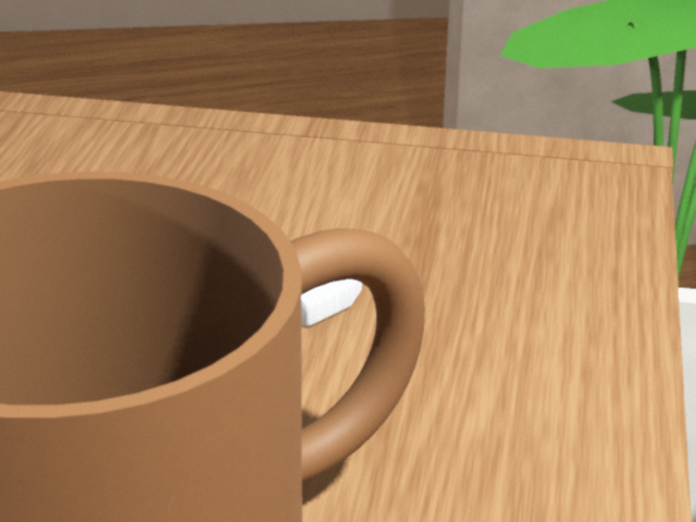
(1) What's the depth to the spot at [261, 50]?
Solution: 3480mm
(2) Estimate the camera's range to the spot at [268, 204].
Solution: 425mm
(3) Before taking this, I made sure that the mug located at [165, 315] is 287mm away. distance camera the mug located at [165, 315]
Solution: 287mm
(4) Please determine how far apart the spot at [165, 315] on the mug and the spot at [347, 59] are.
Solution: 3191mm
